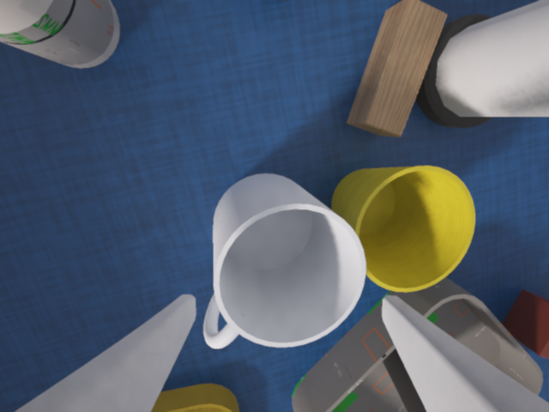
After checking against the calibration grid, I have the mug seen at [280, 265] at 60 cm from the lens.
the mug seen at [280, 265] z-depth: 60 cm
